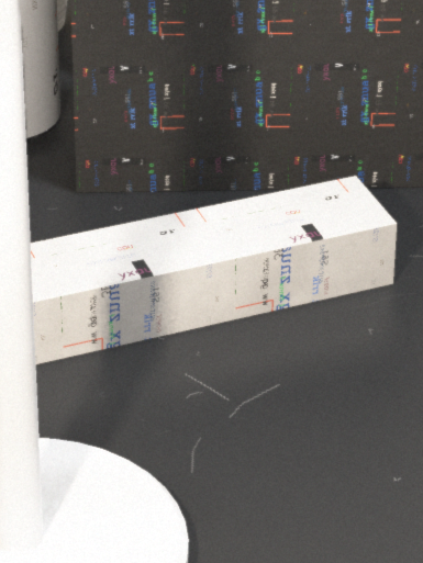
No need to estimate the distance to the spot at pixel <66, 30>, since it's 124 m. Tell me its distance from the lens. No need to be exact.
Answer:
124 m can't be right. It looks like about 124 centimetres.
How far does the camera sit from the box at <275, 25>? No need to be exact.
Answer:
105 centimetres
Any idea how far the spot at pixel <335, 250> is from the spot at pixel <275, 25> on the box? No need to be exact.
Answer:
12 centimetres
